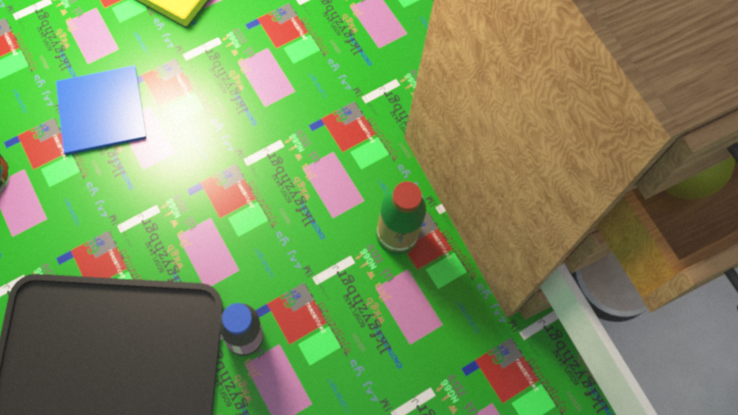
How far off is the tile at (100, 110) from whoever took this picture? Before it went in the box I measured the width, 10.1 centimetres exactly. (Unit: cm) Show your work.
True size ≈ 10.1 cm (as stated)
Opposite edges: (60, 118), (141, 102)
Size in pixels = sqrt((141 - 60)^2 + (118 - 102)^2) = 83 px
Focal length ≈ 870 px
Distance from the camera = focal length * true size / size in pixels = 870 * 10.1 / 83 = 105.9 cm
